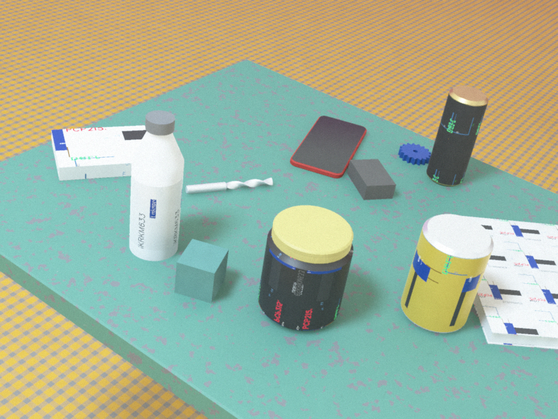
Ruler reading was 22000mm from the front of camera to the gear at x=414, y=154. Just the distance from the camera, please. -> About 1117mm, going by the photo. Is 22000mm a typo?
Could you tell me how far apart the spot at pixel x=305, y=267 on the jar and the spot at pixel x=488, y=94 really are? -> about 2331mm
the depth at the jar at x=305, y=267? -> about 741mm
